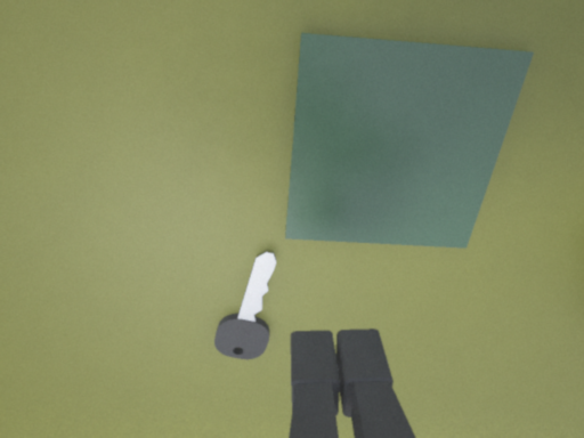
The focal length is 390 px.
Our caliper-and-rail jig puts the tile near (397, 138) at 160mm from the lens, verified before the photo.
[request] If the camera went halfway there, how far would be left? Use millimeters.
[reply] 80mm
